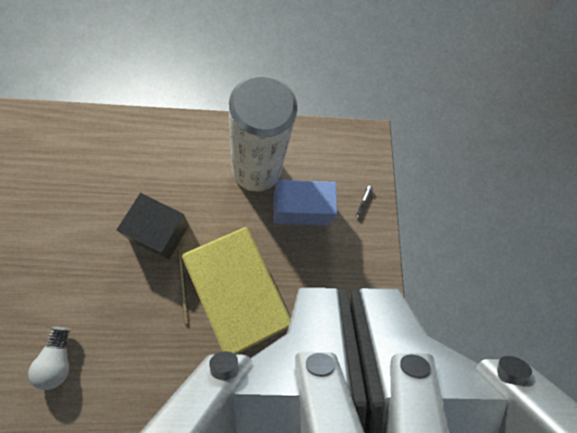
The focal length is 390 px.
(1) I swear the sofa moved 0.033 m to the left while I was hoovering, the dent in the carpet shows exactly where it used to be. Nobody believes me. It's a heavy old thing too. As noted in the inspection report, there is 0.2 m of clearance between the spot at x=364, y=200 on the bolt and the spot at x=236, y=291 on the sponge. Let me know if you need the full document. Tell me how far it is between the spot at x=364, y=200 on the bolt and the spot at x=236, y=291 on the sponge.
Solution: No need to estimate: it's 0.2 m.
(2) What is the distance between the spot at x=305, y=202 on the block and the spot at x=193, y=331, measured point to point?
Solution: It comes to 0.191 m.
